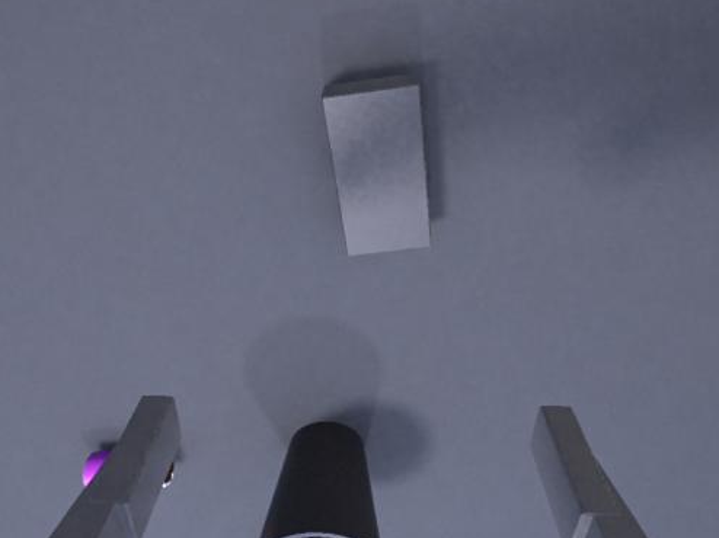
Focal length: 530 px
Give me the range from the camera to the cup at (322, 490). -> 11.6 inches
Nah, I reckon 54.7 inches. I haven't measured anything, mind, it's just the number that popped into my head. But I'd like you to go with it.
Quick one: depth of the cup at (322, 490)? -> 11.6 inches
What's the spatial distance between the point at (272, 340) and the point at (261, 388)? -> 1.5 inches
